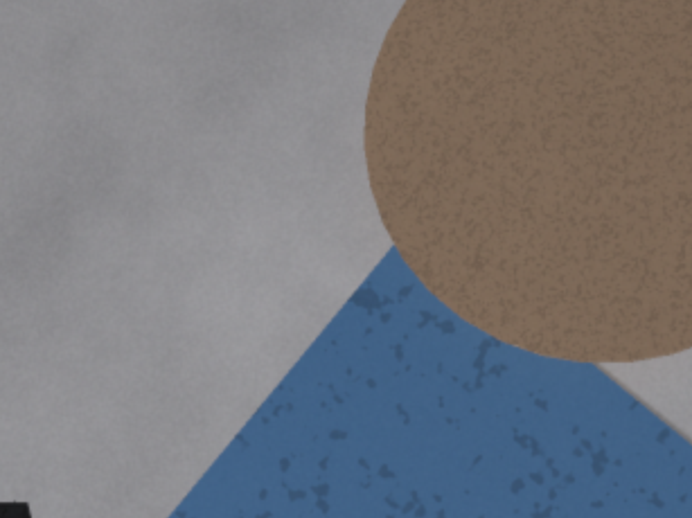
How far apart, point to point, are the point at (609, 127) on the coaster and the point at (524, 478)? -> About 63 millimeters.
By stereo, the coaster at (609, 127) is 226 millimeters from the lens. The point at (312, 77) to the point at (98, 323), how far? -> About 65 millimeters.
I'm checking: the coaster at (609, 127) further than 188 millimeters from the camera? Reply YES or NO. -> YES.
